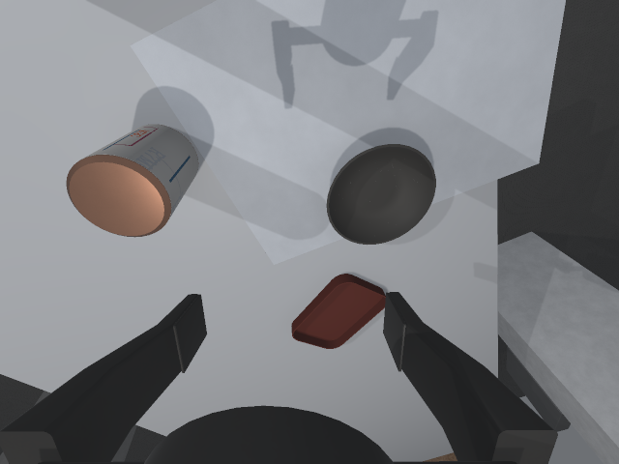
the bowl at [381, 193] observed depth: 353 mm
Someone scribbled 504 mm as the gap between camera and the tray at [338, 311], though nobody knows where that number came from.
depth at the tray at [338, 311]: 490 mm
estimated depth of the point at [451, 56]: 273 mm
